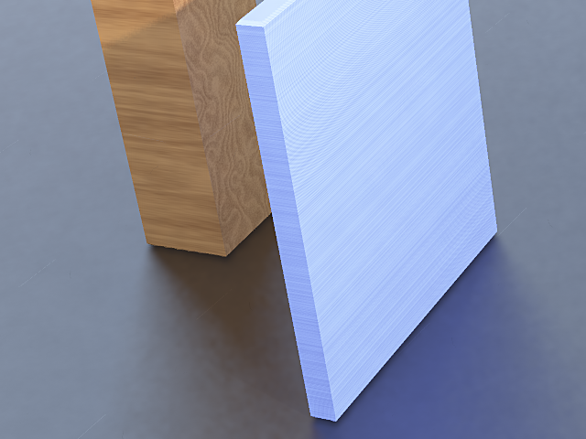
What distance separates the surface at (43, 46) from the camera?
The surface at (43, 46) sits about 3.36 metres away.

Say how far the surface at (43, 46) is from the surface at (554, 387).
Around 1.45 metres, point to point.

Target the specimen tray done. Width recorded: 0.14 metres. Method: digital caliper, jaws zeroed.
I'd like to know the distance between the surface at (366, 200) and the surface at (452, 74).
The distance is about 0.25 metres.

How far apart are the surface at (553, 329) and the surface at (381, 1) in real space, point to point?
That's roughly 0.46 metres.

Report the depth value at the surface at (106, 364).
Looks like 2.41 metres.

